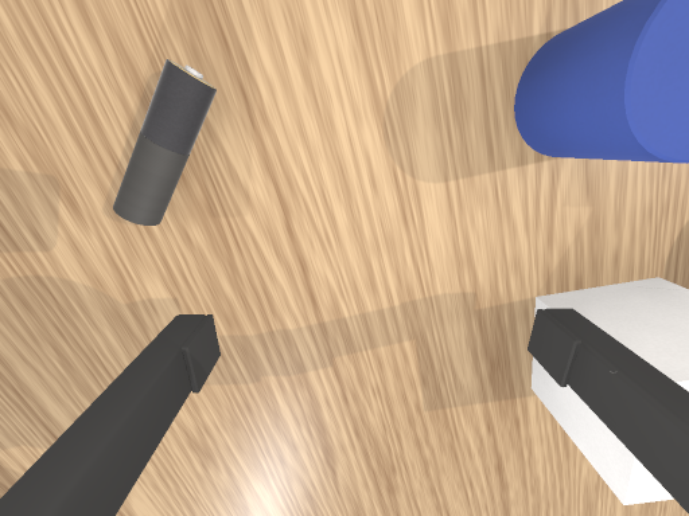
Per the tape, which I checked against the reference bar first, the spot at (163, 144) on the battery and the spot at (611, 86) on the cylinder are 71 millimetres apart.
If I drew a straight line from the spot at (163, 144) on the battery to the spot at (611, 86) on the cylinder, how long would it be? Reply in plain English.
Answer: Based on your figure, 71 millimetres.
